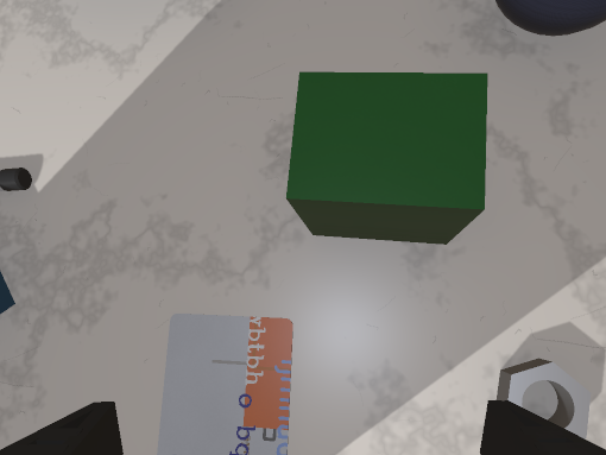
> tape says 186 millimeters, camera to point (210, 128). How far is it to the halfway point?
93 millimeters.
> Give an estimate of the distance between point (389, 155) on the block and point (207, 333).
101 millimeters.
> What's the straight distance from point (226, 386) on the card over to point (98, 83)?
146 millimeters.
